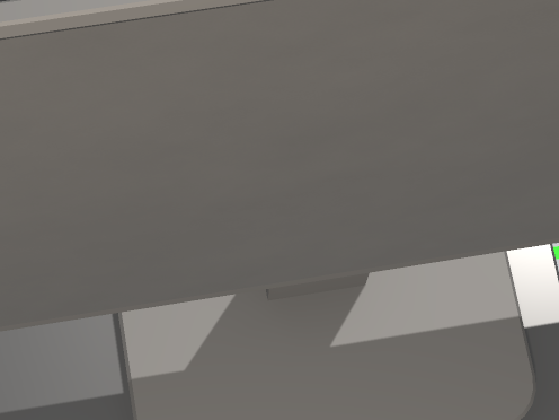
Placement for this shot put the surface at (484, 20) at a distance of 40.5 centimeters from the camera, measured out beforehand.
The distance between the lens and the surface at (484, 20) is 40.5 centimeters.
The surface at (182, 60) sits 39.5 centimeters from the camera.
